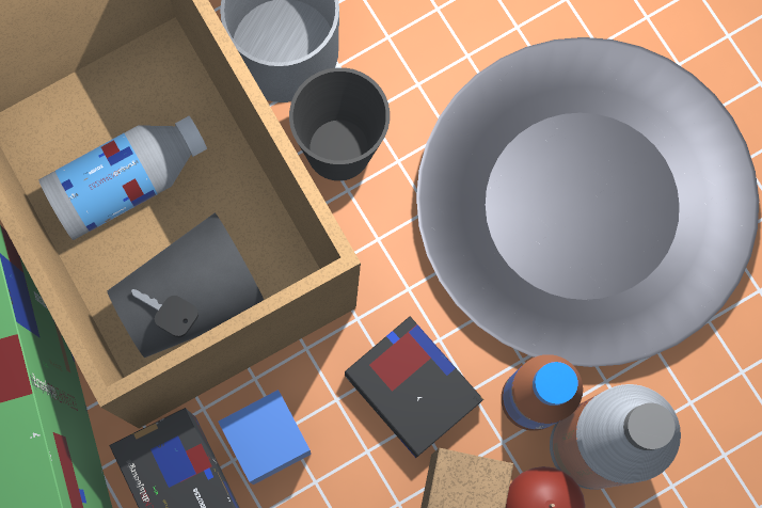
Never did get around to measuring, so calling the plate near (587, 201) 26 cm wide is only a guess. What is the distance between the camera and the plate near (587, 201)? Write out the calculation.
Physical size ≈ 26.8 cm
Edges: (468, 82), (706, 320)
Size in pixels = √((706 − 468)² + (320 − 82)²) = 337 px
Focal length ≈ 1250 px
Distance = focal length × physical size ÷ size in pixels = 1250 × 26.8 ÷ 337 = 99.4 cm
